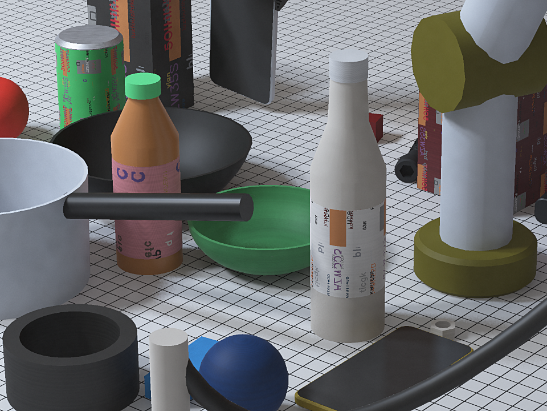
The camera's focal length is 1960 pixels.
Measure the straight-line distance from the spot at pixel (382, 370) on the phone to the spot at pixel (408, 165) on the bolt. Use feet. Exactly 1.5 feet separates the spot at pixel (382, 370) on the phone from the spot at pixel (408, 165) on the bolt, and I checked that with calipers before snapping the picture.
1.5

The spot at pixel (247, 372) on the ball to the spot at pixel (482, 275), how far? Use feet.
1.1

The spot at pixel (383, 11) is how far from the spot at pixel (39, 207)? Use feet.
3.3

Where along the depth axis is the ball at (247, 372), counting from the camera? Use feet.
5.3

